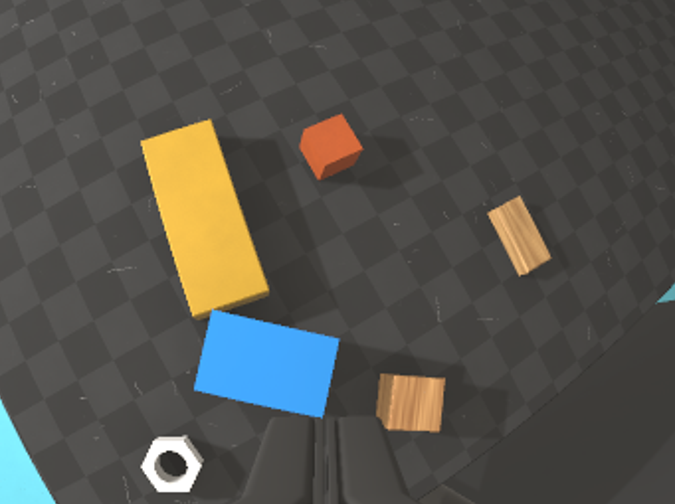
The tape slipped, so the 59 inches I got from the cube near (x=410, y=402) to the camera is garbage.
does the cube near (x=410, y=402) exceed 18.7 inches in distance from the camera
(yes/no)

No

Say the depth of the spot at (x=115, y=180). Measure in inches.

14.2

